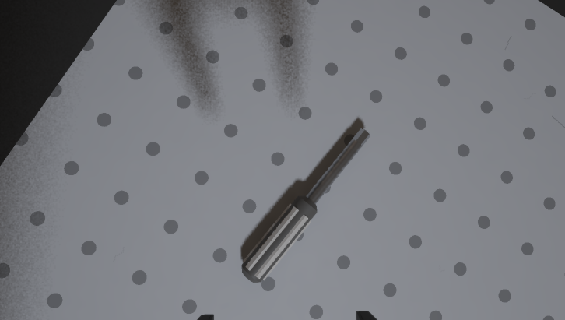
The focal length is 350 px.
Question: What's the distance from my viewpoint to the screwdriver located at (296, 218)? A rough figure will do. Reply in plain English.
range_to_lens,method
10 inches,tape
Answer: The screwdriver located at (296, 218) has a depth from the camera of 10 inches.

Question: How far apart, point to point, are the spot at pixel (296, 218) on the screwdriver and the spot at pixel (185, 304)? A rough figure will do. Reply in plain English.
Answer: The direct distance between the spot at pixel (296, 218) on the screwdriver and the spot at pixel (185, 304) works out to 4 inches.

